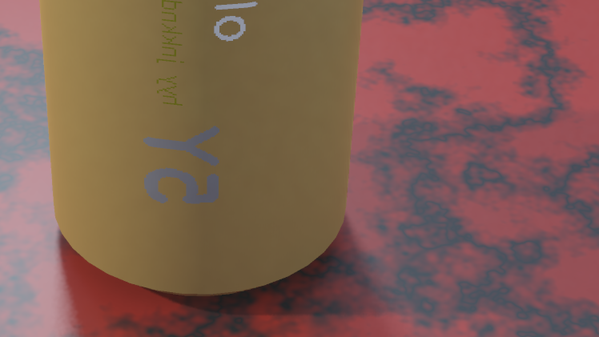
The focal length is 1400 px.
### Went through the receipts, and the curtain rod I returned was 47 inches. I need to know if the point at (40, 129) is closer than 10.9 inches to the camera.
no

